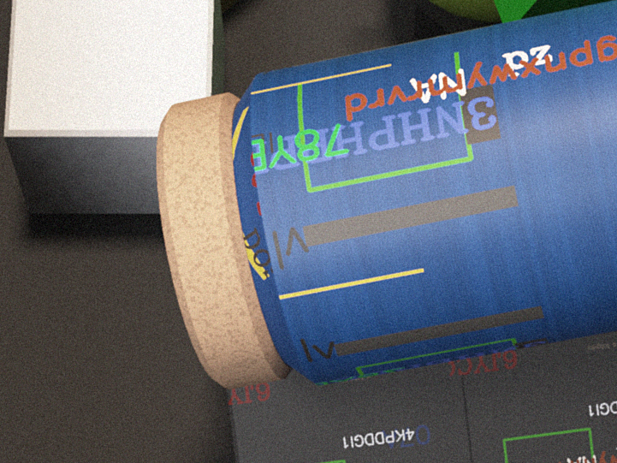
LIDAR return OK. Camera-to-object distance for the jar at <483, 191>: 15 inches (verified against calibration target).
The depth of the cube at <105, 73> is 20 inches.
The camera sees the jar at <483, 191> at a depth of 15 inches.
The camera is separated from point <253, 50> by 22 inches.
